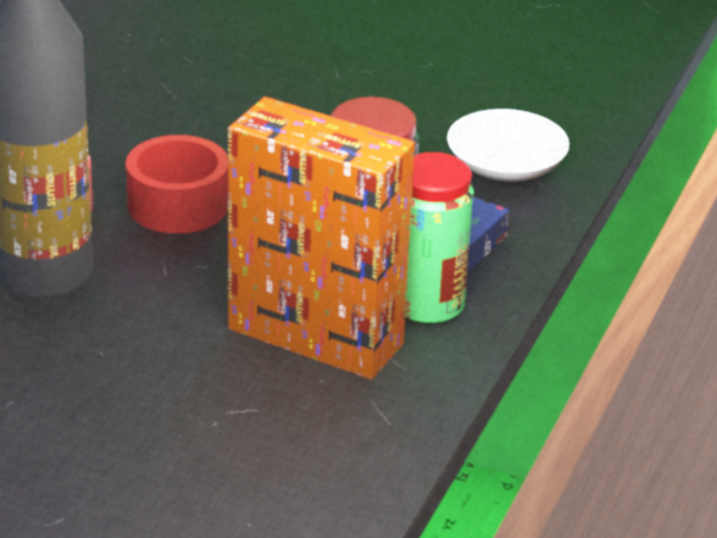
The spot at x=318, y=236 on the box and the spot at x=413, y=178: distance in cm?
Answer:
11
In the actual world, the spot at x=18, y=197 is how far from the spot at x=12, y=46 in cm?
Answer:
14
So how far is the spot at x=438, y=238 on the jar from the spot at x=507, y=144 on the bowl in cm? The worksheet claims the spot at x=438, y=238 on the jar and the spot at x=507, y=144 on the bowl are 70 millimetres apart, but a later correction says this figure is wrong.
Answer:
32
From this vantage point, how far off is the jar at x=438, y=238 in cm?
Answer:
177
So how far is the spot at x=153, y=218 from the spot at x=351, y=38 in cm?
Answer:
42
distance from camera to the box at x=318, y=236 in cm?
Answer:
170
